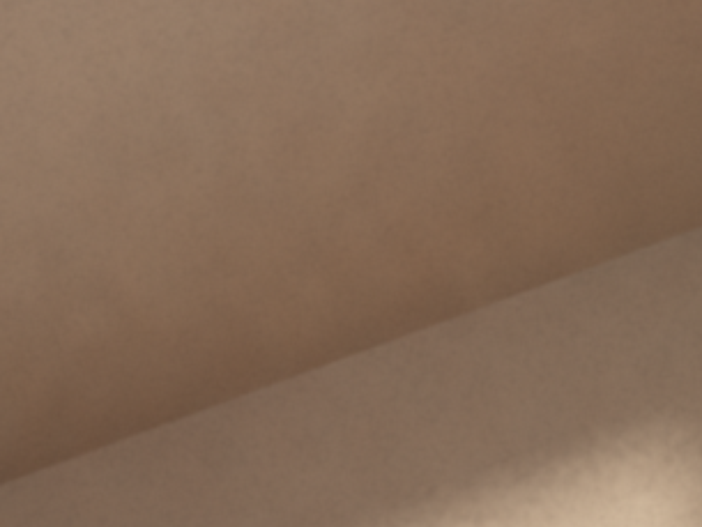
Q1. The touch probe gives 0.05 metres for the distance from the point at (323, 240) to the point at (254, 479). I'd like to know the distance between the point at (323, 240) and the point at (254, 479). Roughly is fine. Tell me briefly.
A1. 0.05 metres, as you mentioned.

